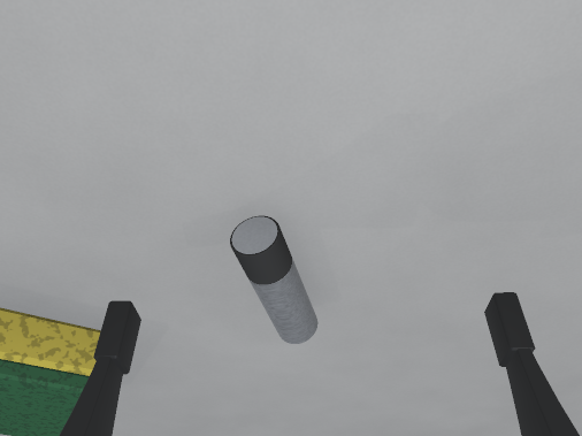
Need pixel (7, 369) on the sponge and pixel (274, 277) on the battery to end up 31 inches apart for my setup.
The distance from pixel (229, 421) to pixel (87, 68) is 8 inches.
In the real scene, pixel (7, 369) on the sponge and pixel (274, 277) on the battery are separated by 3.8 inches, point to point.
